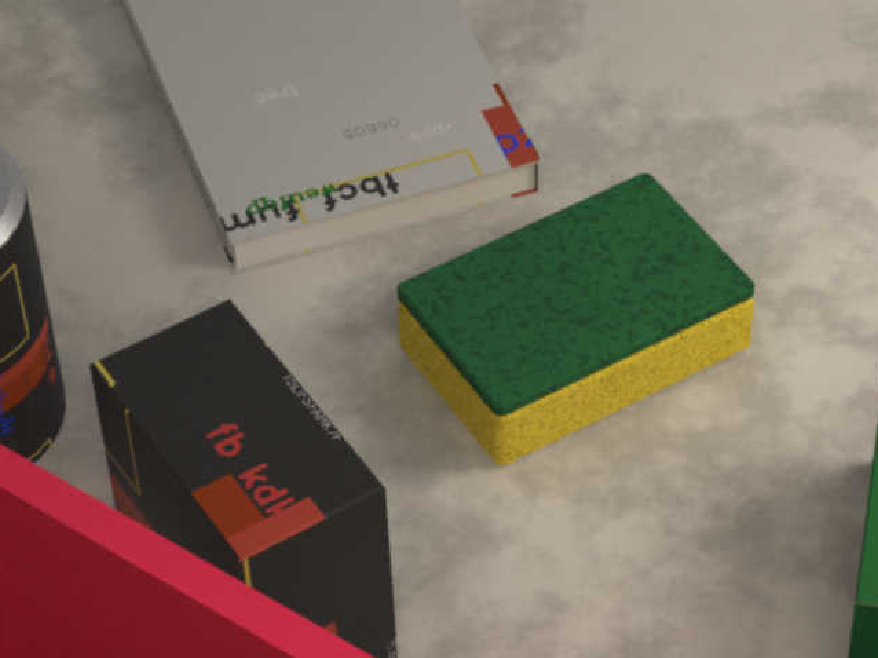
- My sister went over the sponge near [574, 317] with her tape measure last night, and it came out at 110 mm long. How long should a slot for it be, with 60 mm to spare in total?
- 170 mm
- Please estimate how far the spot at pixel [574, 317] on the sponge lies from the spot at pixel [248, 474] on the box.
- about 170 mm
